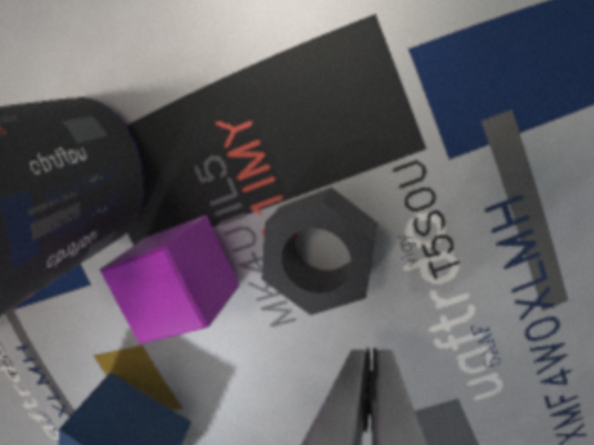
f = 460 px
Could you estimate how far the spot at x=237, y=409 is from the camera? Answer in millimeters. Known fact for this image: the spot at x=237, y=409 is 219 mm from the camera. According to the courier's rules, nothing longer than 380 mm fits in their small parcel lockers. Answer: 219 mm
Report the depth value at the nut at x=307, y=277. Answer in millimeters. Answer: 173 mm
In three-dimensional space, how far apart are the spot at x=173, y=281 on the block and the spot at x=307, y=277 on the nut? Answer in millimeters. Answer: 50 mm
